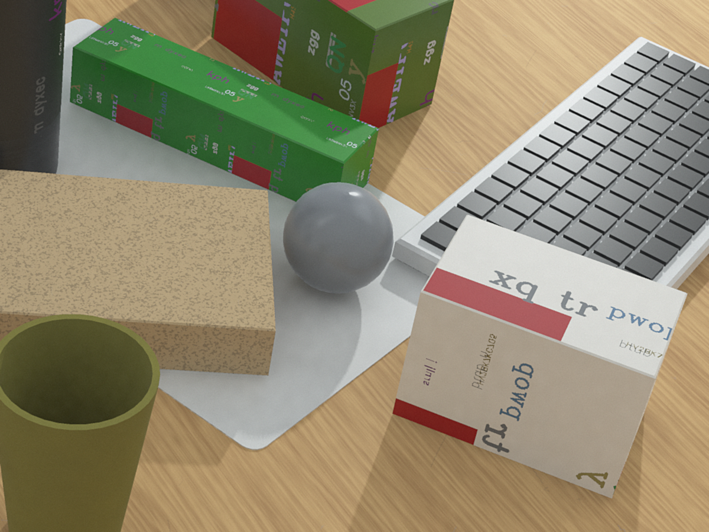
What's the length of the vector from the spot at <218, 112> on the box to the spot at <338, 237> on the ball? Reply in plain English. Measured point to point, the spot at <218, 112> on the box and the spot at <338, 237> on the ball are 0.129m apart.
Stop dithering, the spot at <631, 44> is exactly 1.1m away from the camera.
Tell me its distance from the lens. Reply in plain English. The range from the camera to the spot at <631, 44> is 1.1m.
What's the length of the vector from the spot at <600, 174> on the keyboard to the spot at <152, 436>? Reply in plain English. The Euclidean distance from the spot at <600, 174> on the keyboard to the spot at <152, 436> measures 0.333m.
